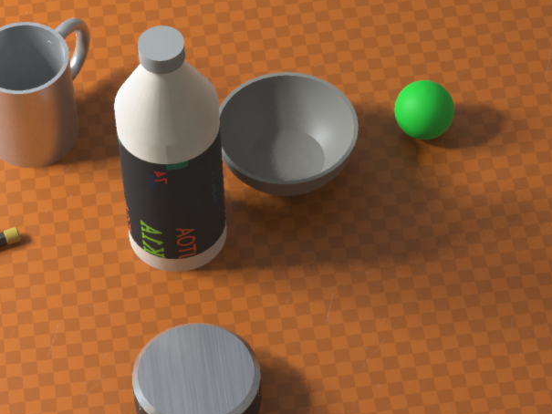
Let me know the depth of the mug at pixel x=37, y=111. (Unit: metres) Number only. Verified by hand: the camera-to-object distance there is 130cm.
1.3
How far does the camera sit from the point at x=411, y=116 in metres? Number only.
1.32
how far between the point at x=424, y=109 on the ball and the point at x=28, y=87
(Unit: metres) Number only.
0.22
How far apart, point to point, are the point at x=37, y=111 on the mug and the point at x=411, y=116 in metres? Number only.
0.2
